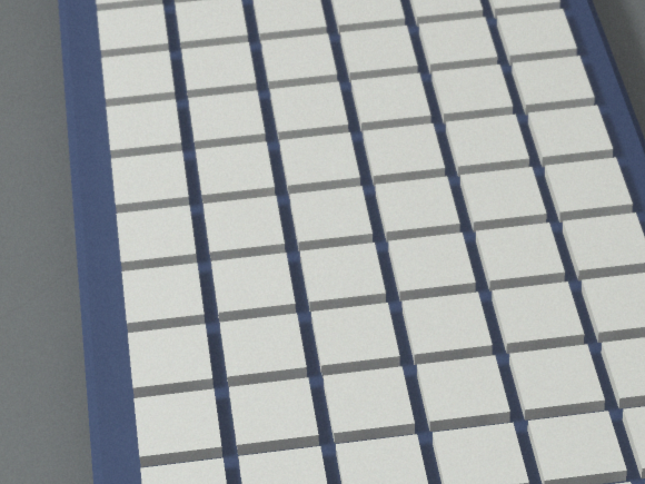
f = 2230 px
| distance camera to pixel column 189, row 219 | 48 centimetres |
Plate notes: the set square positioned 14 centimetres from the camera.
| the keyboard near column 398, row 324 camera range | 46 centimetres |
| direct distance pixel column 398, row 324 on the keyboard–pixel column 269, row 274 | 3 centimetres |
